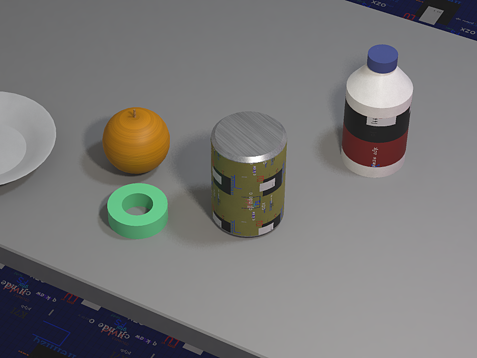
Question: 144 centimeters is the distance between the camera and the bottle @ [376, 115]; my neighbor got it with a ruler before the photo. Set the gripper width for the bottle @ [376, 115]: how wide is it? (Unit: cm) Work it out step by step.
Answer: Depth = 144.0 cm (your figure)
Opposite edges: (344, 107), (410, 113)
Size in the image = √((410 - 344)² + (113 - 107)²) = 66 px
Focal length ≈ 1420 px
Real size = depth · size in the image / focal length = 144.0 · 66 / 1420 = 6.7 cm
